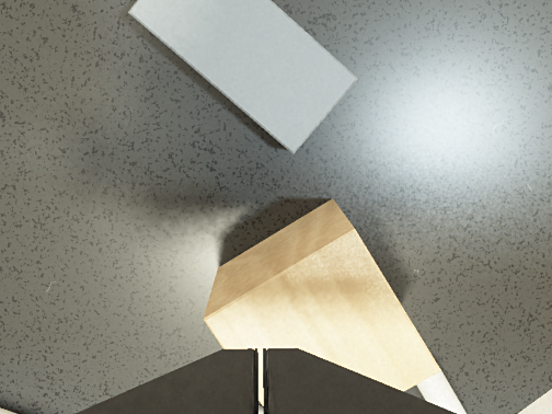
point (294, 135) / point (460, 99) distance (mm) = 61
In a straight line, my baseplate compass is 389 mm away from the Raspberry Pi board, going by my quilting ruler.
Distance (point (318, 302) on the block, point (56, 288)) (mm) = 104
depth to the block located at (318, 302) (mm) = 146
